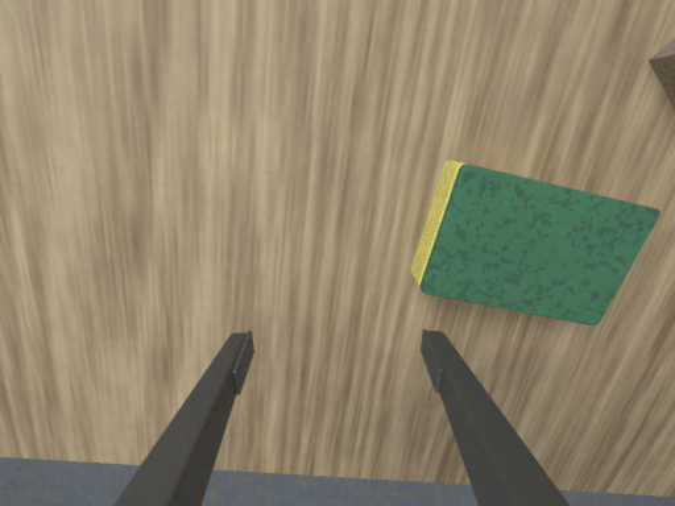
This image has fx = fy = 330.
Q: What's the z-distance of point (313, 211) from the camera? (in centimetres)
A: 18.6
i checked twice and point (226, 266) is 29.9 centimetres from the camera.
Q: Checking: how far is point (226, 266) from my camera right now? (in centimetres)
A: 29.9
